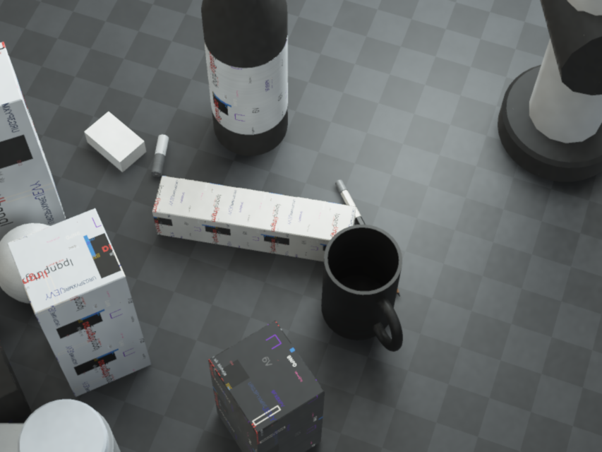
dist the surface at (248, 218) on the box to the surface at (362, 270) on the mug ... 118mm
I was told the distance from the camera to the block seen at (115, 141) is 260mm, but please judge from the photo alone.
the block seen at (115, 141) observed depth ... 1140mm
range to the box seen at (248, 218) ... 1070mm
